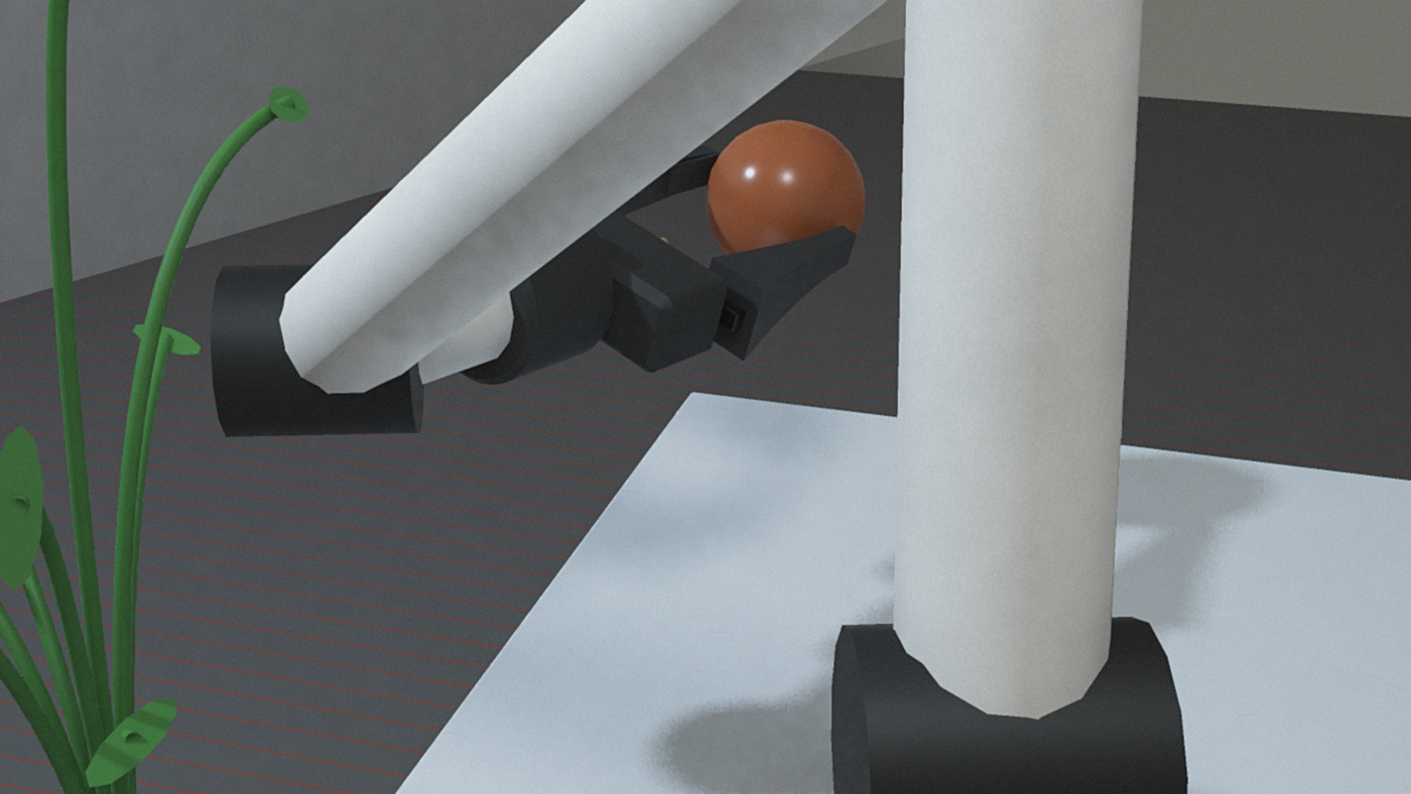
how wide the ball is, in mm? 68 mm
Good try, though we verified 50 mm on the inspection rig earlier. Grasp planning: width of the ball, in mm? 50 mm
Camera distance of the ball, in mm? 586 mm
